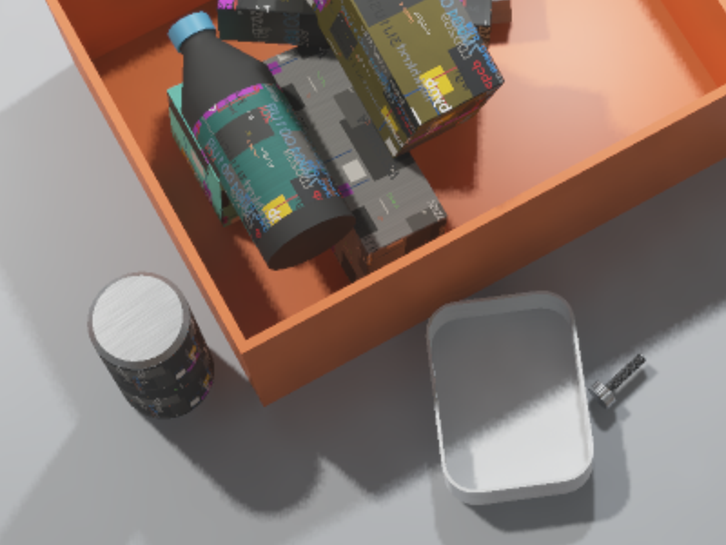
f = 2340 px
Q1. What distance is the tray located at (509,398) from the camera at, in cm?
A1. 160

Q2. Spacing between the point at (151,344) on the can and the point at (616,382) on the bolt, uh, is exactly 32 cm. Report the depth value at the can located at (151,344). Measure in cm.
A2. 152

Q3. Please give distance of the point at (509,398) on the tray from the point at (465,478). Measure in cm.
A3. 6

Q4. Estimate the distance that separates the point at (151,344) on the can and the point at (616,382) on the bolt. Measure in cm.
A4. 32

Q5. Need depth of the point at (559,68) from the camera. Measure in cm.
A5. 169

